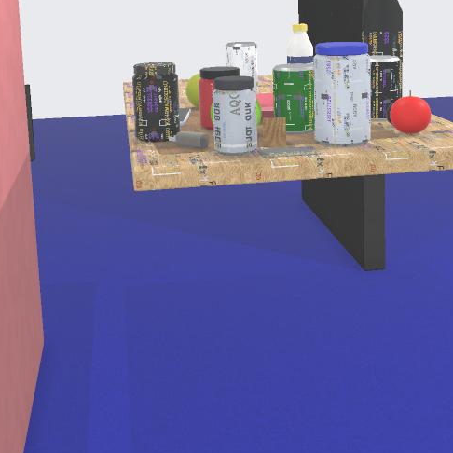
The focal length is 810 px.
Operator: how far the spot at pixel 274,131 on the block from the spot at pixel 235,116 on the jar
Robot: The distance is about 0.096 m.
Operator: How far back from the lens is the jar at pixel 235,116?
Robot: Estimated at 1.171 m.
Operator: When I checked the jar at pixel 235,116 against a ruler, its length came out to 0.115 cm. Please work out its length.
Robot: I think there's been a mix-up: it looks like 0.115 m, not 0.115 cm.
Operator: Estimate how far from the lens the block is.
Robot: Its depth is about 1.242 m.
